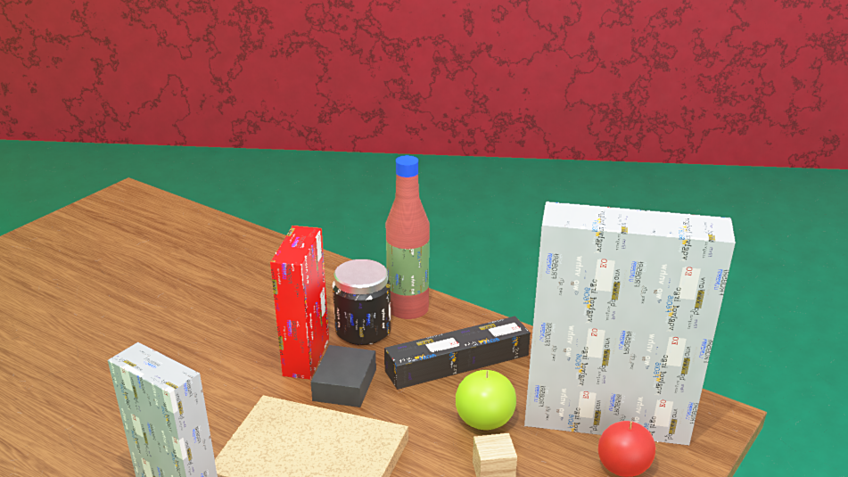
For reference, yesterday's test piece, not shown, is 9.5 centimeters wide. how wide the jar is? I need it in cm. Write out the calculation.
Distance: about 127.9 cm
Edges: (334, 302), (390, 301)
Apparent size = sqrt((390 - 334)^2 + (302 - 301)^2) = 56 px
Focal length: about 950 px
Real size = distance * apparent size / focal length = 127.9 * 56 / 950 = 7.5 cm
